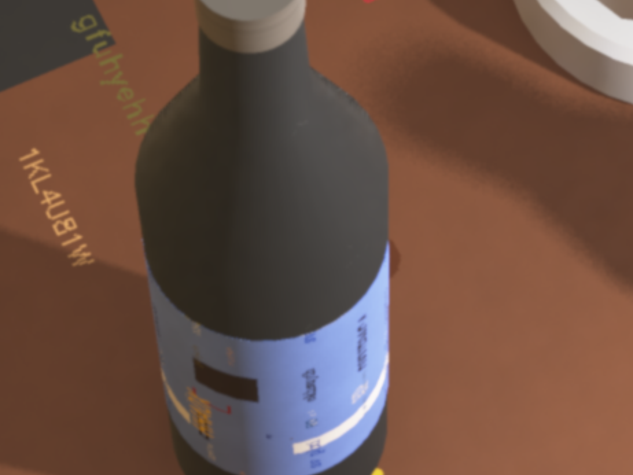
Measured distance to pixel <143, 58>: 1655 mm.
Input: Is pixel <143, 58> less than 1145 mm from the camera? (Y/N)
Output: N.
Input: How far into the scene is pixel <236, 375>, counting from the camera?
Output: 1385 mm from the camera.
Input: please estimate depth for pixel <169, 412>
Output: 1507 mm from the camera.
